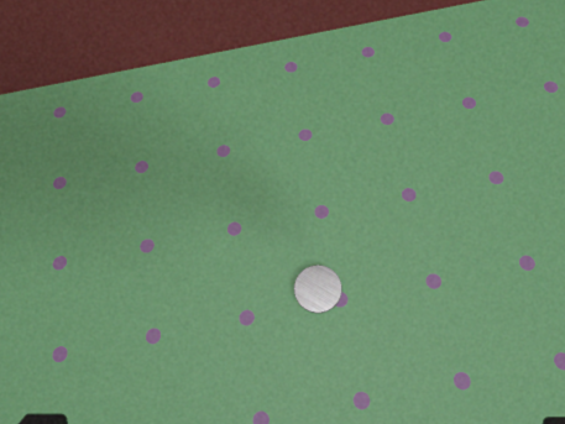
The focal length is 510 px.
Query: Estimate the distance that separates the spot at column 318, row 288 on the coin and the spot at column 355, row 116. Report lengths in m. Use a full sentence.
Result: Between the spot at column 318, row 288 on the coin and the spot at column 355, row 116, the distance is 0.08 m.
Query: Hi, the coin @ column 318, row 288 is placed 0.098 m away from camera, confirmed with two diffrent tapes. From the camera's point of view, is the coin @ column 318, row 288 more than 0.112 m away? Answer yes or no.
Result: No
